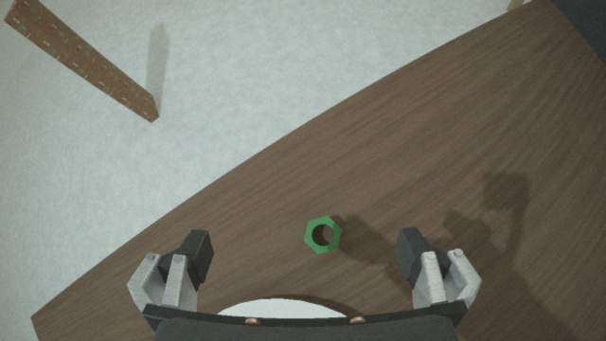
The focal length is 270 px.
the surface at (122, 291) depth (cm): 27.3
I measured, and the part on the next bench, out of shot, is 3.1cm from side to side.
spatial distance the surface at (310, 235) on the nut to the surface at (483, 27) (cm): 37.3
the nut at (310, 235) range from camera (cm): 24.3
